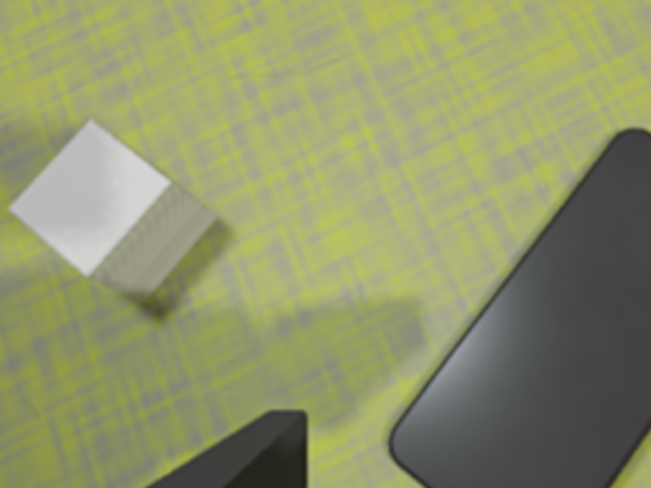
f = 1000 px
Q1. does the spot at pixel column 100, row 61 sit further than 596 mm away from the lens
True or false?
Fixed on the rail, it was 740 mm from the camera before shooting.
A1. True

